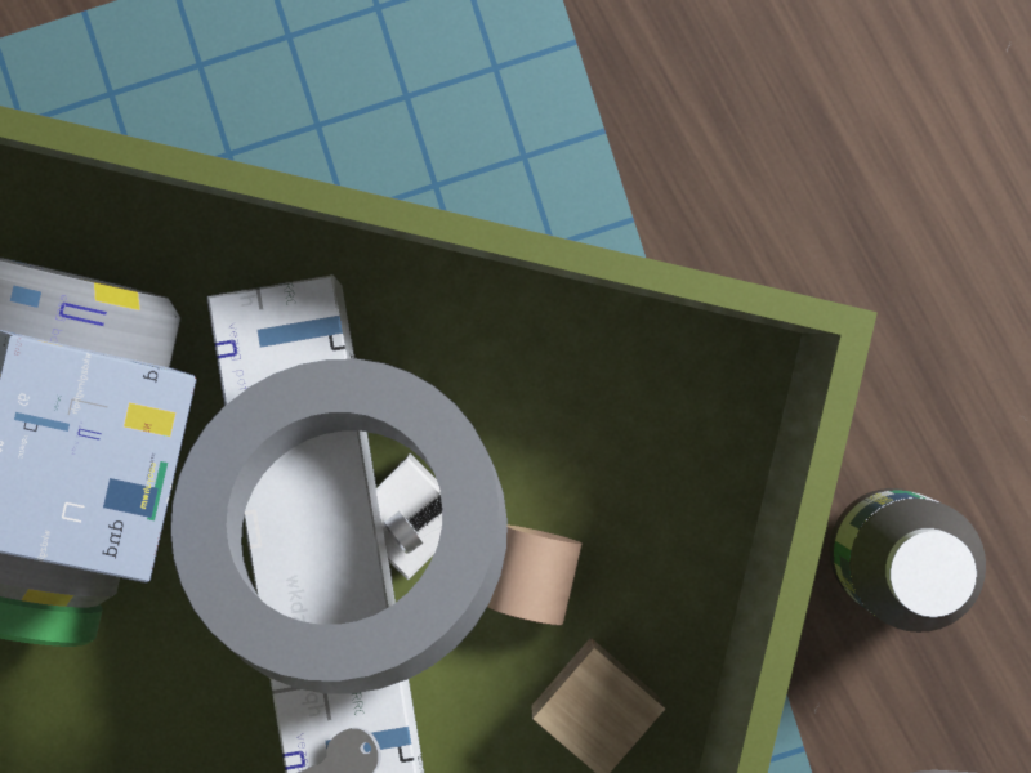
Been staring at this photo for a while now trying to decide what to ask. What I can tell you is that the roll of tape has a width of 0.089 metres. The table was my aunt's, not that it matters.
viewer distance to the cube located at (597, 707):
0.819 metres
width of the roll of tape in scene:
0.089 metres
